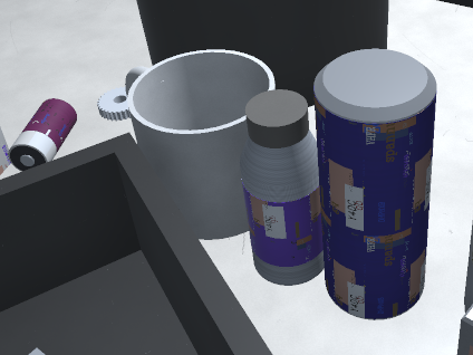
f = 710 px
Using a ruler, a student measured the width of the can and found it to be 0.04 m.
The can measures 0.04 m across.
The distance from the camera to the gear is 0.41 m.
